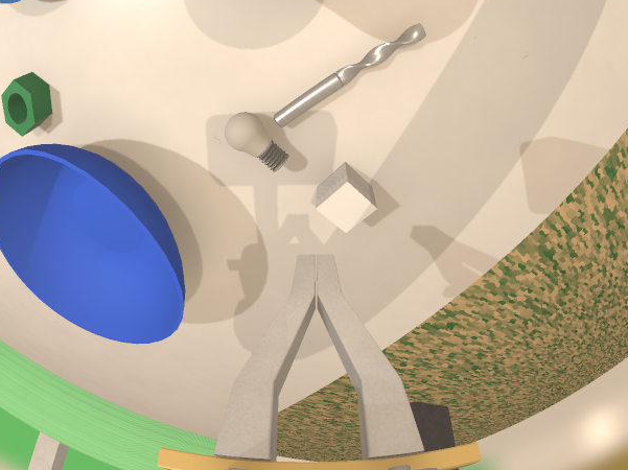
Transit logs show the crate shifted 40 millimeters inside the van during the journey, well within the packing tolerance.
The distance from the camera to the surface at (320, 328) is 302 millimeters.
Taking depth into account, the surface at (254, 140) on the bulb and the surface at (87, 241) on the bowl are 196 millimeters apart.
